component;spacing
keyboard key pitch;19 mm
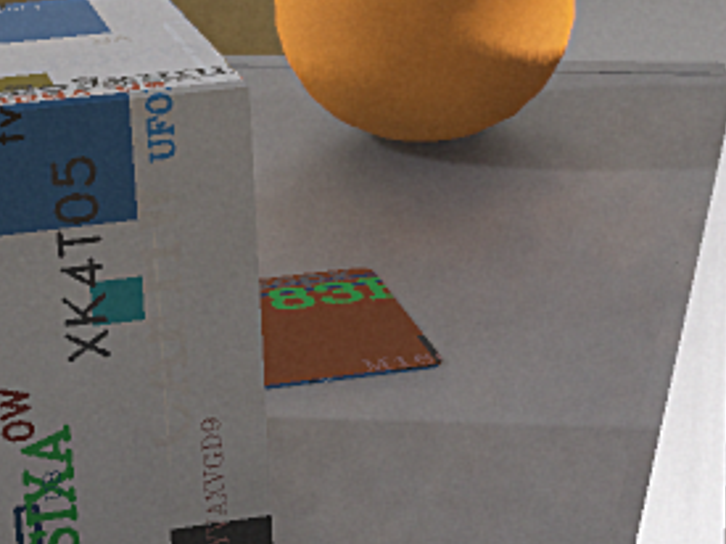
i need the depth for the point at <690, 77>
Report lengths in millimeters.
569 mm
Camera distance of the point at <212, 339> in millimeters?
300 mm
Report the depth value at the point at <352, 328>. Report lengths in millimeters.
405 mm
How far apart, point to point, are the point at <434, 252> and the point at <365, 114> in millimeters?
67 mm
